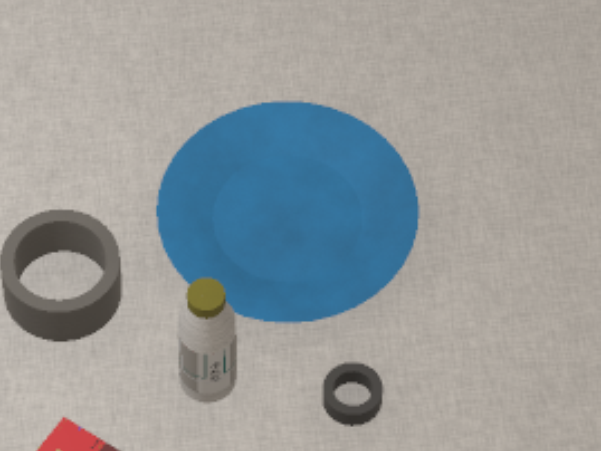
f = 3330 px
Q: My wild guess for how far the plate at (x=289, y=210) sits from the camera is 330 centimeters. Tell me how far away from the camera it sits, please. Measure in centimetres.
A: 281 centimeters
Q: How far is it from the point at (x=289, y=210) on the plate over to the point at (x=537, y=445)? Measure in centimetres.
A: 30 centimeters
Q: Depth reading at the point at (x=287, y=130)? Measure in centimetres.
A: 284 centimeters
